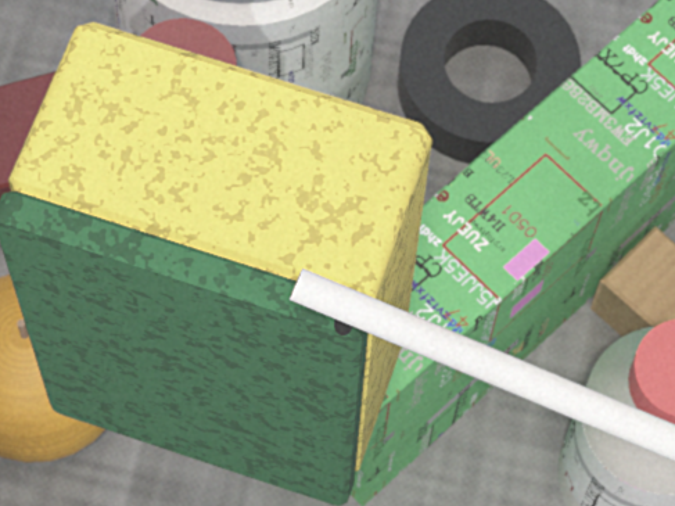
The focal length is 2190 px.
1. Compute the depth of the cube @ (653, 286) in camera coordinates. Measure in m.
0.711
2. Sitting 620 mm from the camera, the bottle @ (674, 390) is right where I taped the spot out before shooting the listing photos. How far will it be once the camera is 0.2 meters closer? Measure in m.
0.42
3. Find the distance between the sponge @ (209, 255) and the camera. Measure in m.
0.349
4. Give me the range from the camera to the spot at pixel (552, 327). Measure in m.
0.727
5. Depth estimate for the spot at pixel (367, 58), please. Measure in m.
0.736
